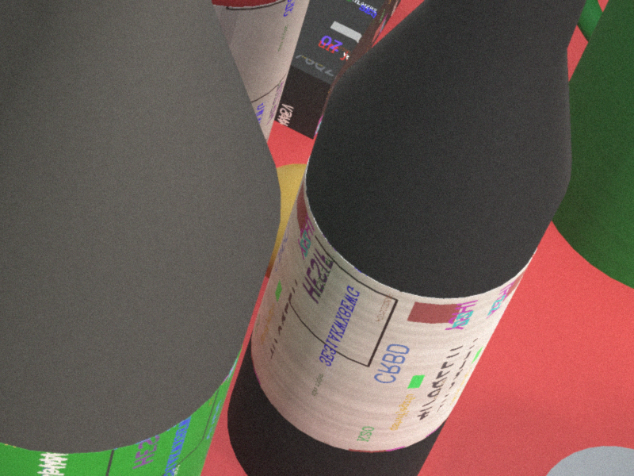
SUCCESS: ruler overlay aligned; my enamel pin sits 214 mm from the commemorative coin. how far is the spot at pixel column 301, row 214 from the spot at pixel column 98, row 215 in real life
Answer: 145 mm.
